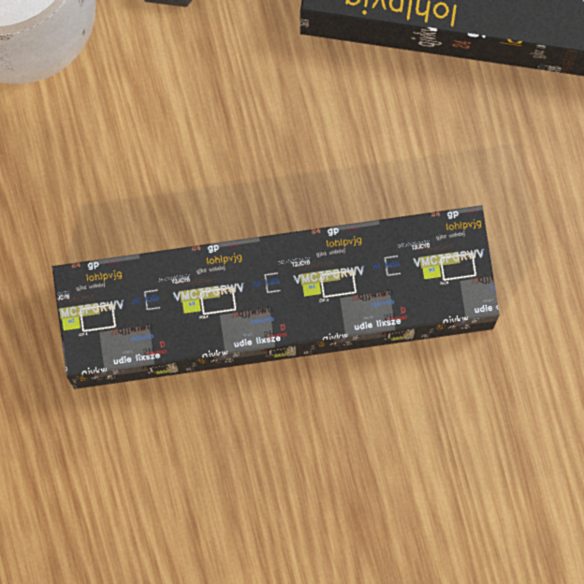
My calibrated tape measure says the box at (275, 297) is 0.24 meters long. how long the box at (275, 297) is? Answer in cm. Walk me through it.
Physical size = 24.0 cm (as stated)
So the length is 24.0 cm.
